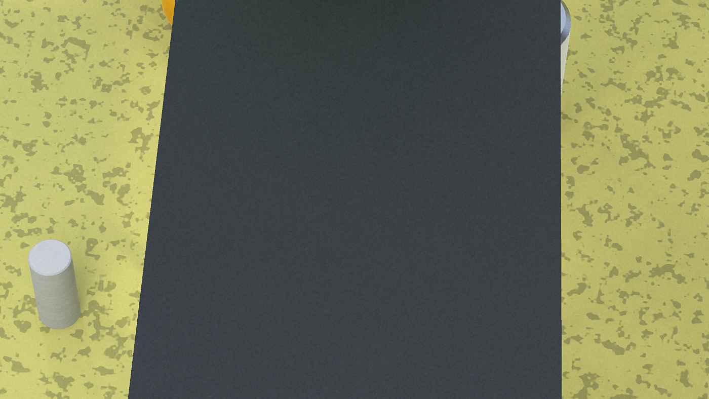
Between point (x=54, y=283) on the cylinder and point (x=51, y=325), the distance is 55 millimeters.
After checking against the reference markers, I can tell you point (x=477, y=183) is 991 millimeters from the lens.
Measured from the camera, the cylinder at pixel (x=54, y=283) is 1589 millimeters away.
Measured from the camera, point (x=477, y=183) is 991 millimeters away.
